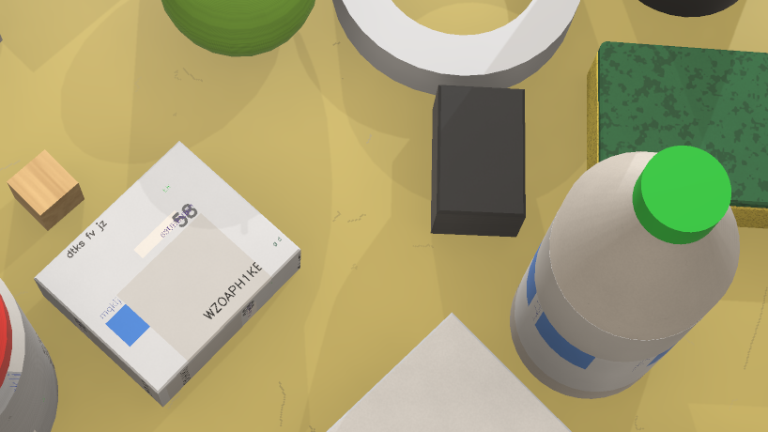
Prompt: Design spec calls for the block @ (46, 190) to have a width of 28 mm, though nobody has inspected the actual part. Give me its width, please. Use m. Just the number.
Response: 0.023

